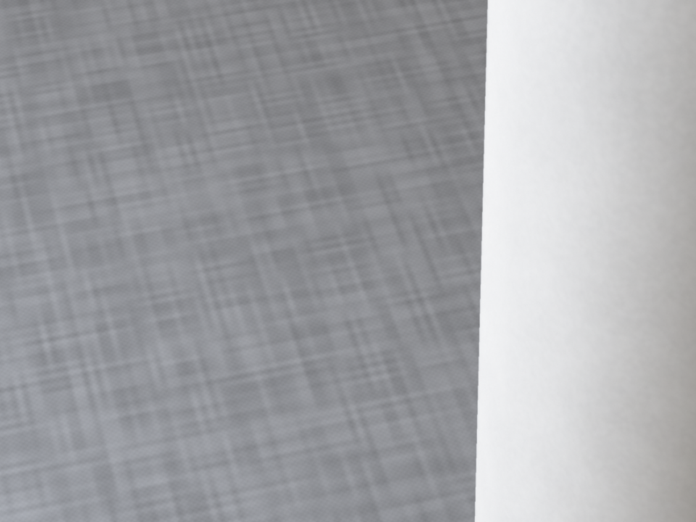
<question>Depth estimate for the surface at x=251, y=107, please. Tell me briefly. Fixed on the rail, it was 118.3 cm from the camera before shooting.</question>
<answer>118.3 cm.</answer>
